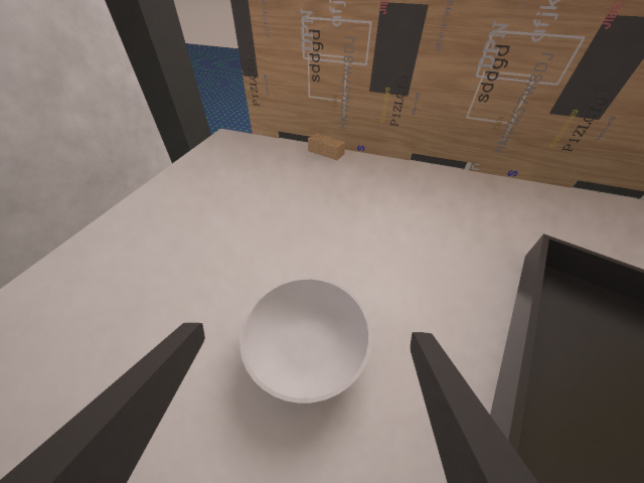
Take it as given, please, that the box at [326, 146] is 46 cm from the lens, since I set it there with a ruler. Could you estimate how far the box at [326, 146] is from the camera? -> 46 cm
